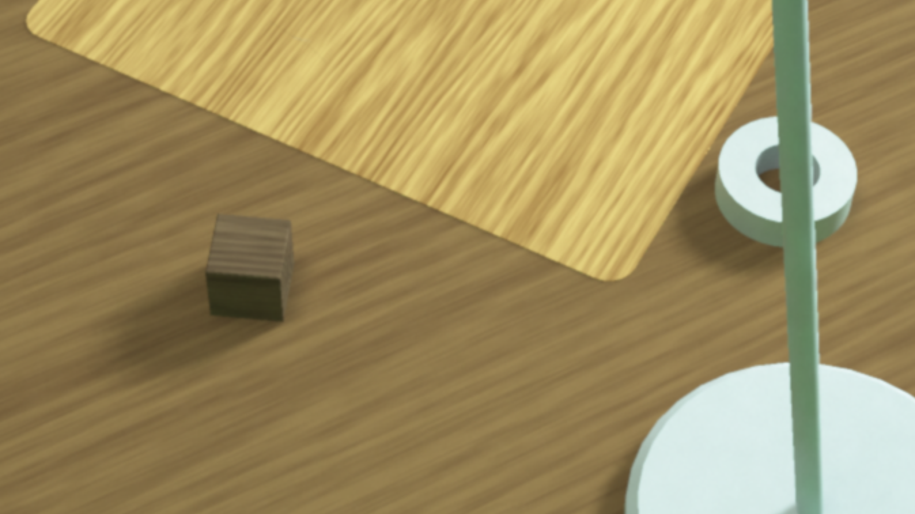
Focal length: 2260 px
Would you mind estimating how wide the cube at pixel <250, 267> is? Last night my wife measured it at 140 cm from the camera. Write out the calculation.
Distance from the camera ≈ 140.0 cm (as stated)
Opposite edges: (207, 264), (291, 271)
Size in the image = √((291 - 207)² + (271 - 264)²) = 84 px
Real size = distance from the camera × size in the image / focal length = 140.0 × 84 / 2260 = 5.2 cm
